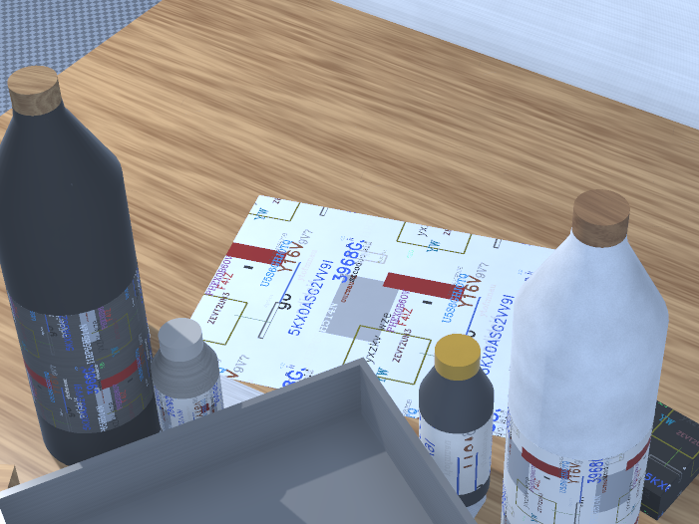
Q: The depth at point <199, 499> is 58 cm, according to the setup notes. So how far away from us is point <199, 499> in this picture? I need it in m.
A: 0.58
